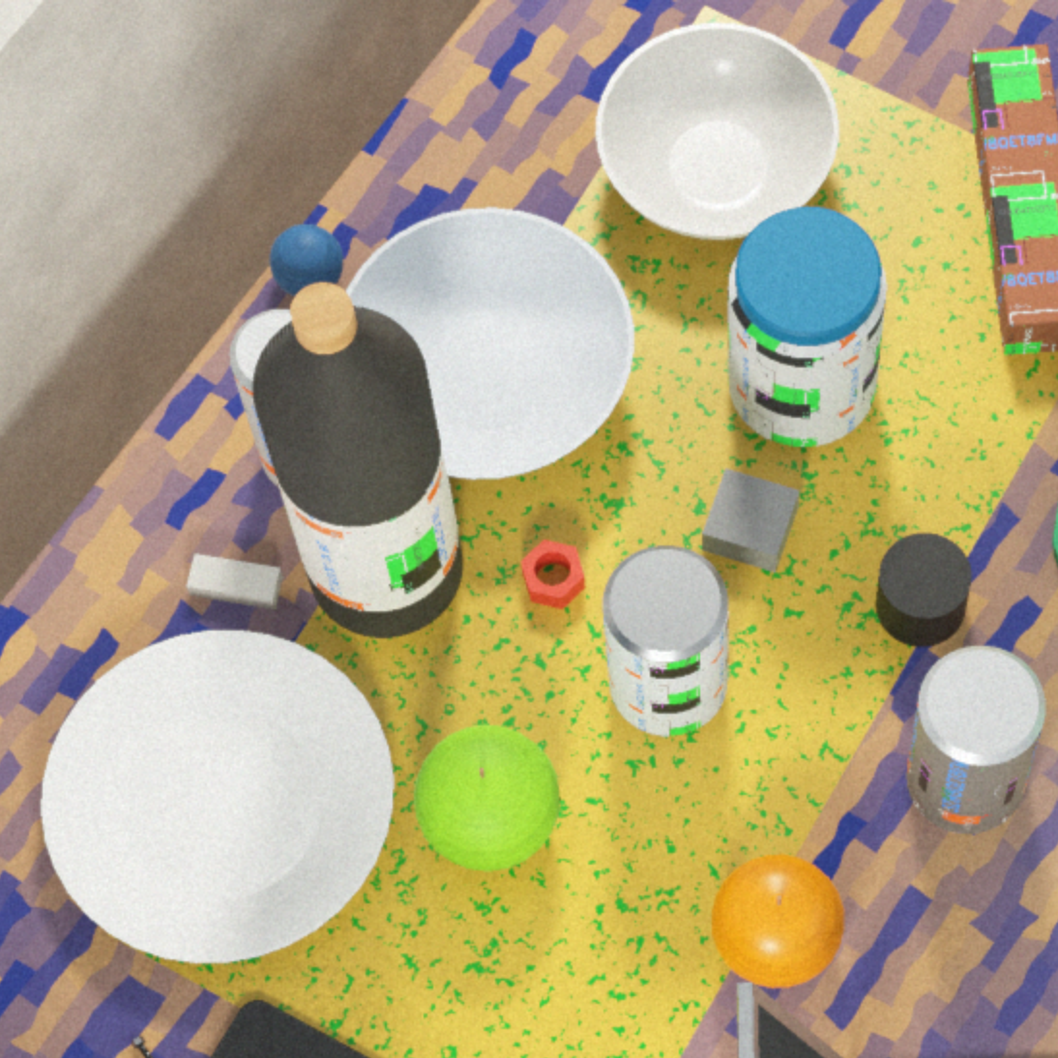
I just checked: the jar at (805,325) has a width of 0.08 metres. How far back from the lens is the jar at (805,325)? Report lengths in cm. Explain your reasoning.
Actual size ≈ 8.0 cm (from the question)
Endpoints: (731, 325), (881, 328)
Apparent size = sqrt((881 - 731)^2 + (328 - 325)^2) = 150 px
Focal length ≈ 3220 px
Depth = focal length * actual size / apparent size = 3220 * 8.0 / 150 = 171.7 cm
